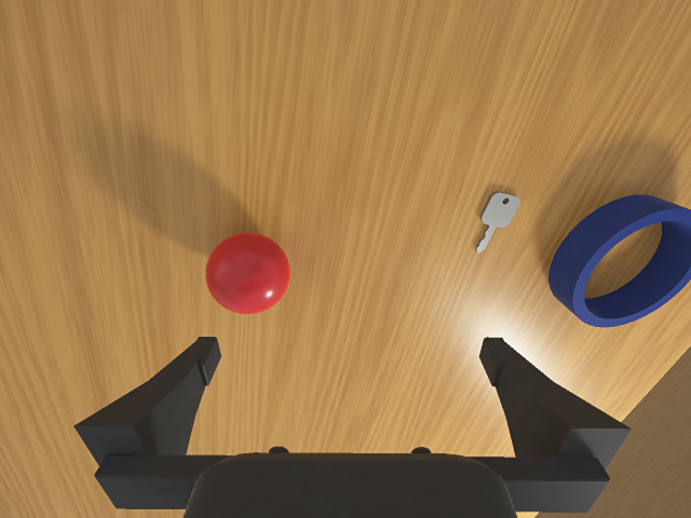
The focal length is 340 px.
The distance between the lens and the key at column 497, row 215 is 20.7 centimetres.
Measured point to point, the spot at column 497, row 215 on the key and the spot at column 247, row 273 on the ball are 15 centimetres apart.
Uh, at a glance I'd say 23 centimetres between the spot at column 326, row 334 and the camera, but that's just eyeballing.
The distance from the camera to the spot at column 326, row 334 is 23.7 centimetres.
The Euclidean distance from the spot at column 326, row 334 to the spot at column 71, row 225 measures 15.8 centimetres.
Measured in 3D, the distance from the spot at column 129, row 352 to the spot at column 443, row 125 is 23.3 centimetres.
